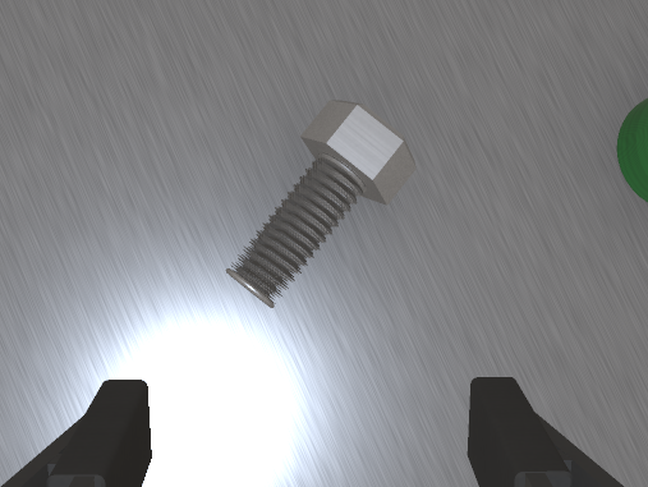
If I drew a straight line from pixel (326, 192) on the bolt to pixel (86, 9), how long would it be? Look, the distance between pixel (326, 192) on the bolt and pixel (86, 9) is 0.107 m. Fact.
It comes to 0.107 m.
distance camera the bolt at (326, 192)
It's 0.248 m away.
